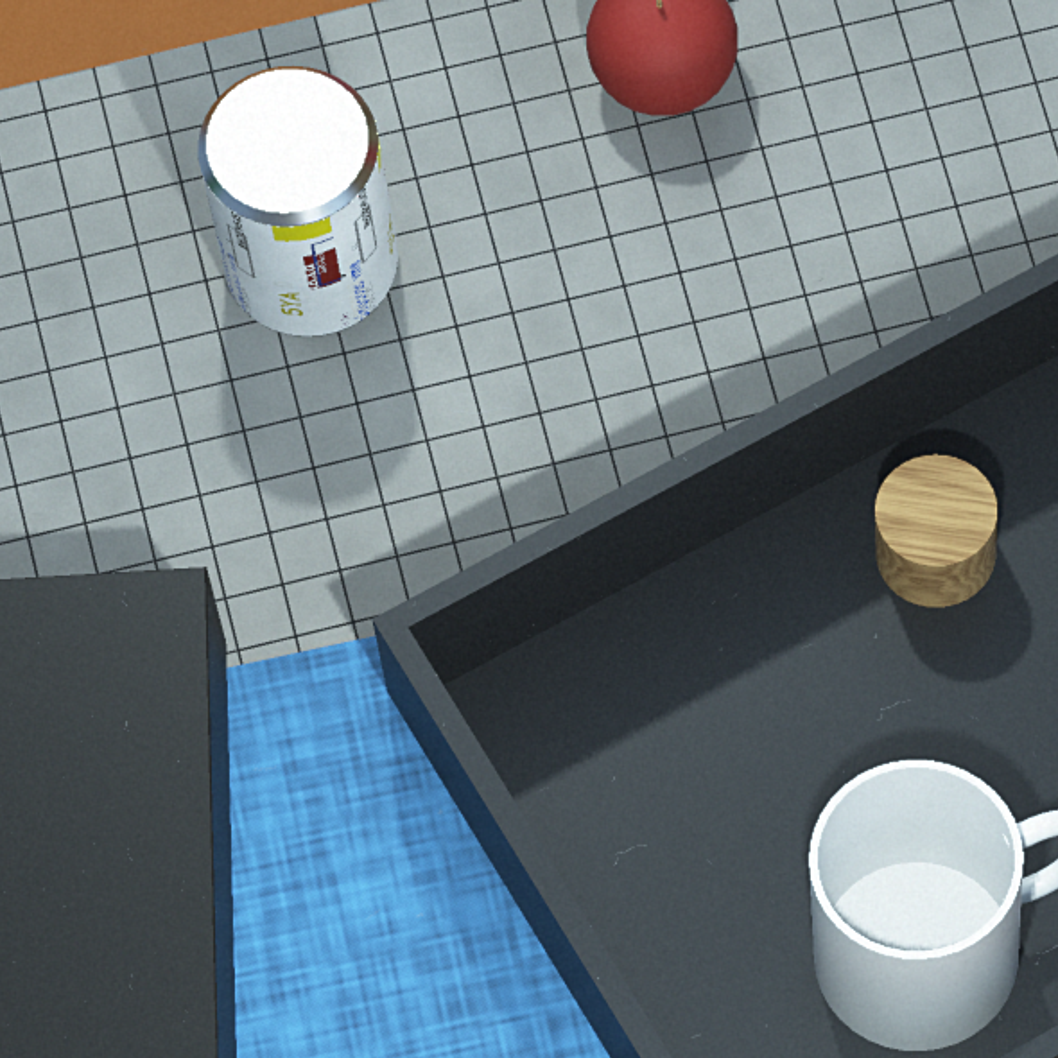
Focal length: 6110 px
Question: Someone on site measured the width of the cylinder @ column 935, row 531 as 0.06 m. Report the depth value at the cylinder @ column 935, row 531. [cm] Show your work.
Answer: True span = 6.0 cm, as given
Opposite edges: (875, 531), (996, 531)
Span in the image = 996 - 875 = 121 px
Distance from the camera = focal length * true span / span in the image = 6110 * 6.0 / 121 = 303.0 cm
